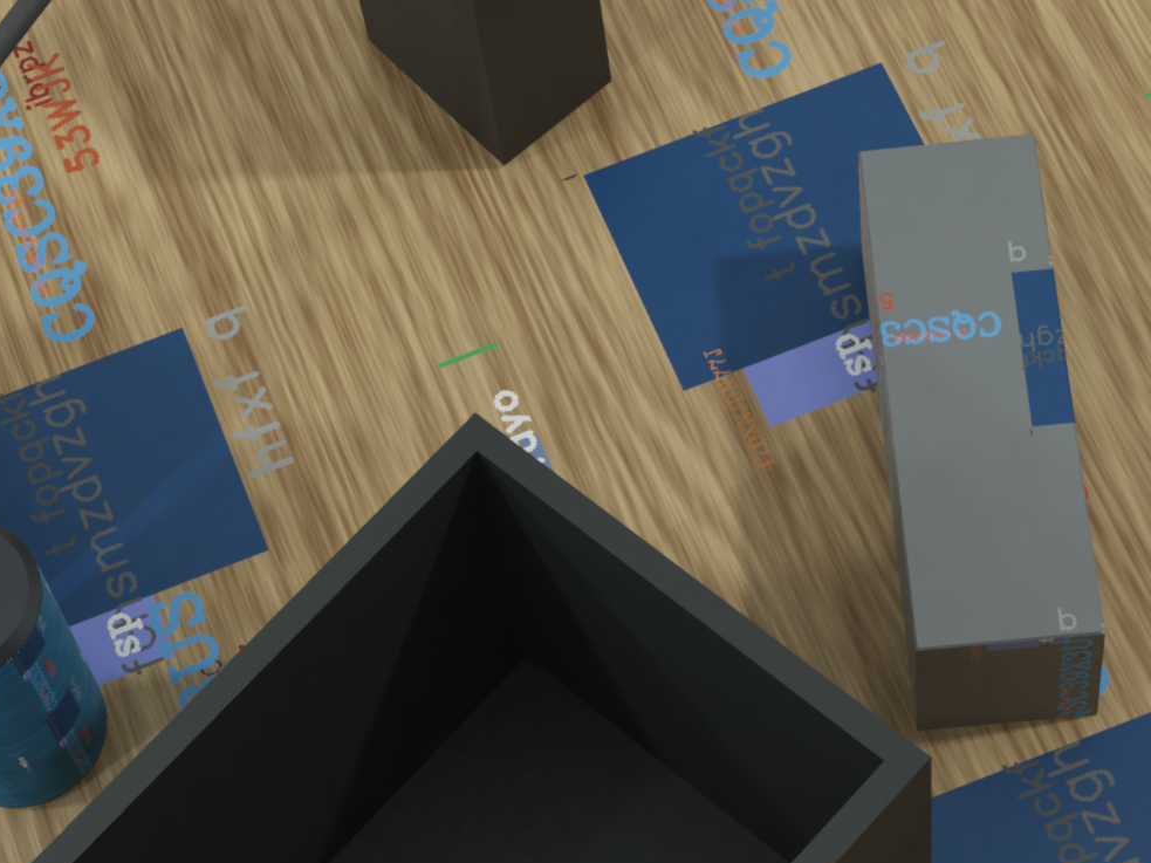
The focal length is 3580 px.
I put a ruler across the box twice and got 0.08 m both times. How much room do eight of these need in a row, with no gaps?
0.64 m

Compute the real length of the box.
0.26 m

